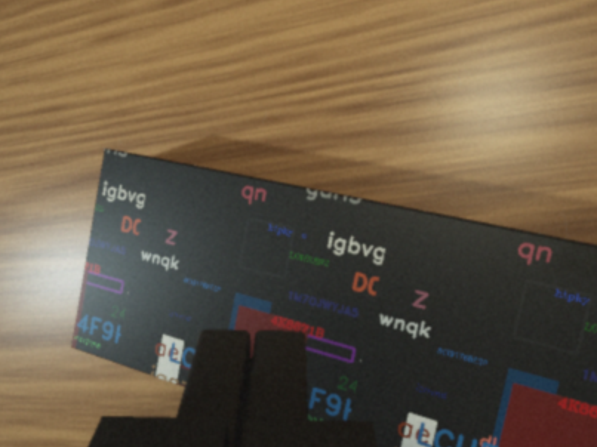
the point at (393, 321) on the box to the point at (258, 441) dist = 122 mm
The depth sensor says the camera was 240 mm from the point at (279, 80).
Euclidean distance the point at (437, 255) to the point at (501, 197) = 55 mm
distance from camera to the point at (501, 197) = 216 mm
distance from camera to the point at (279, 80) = 240 mm
